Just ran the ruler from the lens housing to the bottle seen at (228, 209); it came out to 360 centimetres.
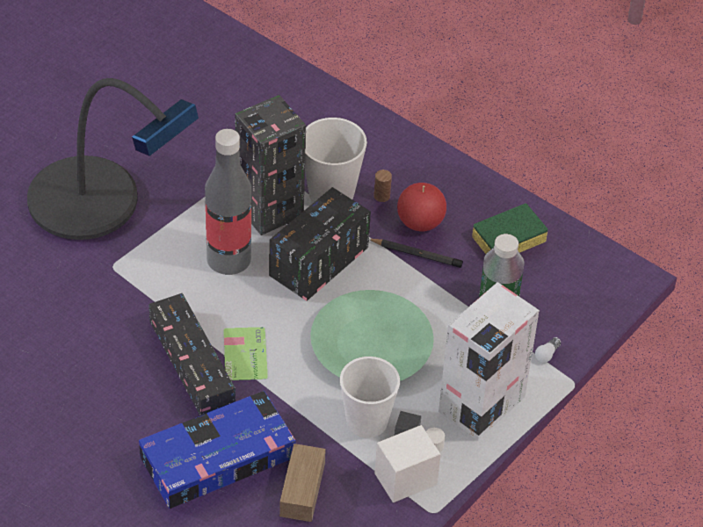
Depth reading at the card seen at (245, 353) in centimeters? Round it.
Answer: Roughly 361 centimetres
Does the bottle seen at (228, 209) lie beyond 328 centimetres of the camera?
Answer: Yep
